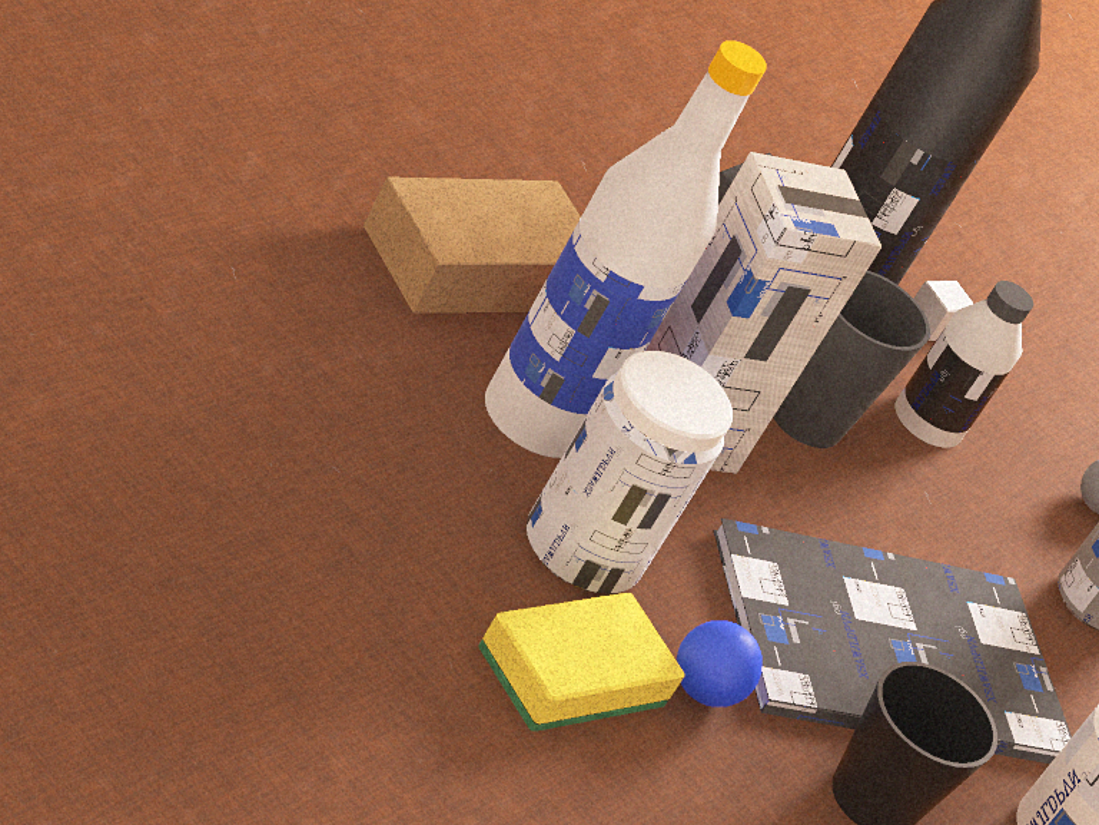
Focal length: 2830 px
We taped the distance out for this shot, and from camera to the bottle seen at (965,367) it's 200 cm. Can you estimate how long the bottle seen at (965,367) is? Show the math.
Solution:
Distance from the camera = 200.0 cm (from the question)
Edge pixels: (917, 435), (1020, 287)
Size in the image = √((1020 - 917)² + (435 - 287)²) = 180 px
Physical size = distance from the camera × size in the image / focal length = 200.0 × 180 / 2830 = 12.7 cm
